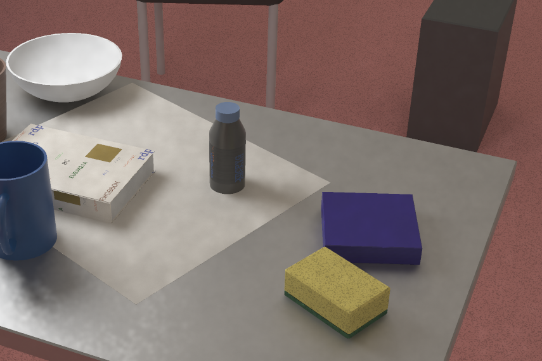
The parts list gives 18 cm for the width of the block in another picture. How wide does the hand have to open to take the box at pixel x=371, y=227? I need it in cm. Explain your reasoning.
Distance ≈ 115.8 cm
Endpoints: (322, 226), (418, 229)
Size in the image = √((418 - 322)² + (229 - 226)²) = 96 px
Focal length ≈ 980 px
Actual size = distance × size in the image / focal length = 115.8 × 96 / 980 = 11.3 cm
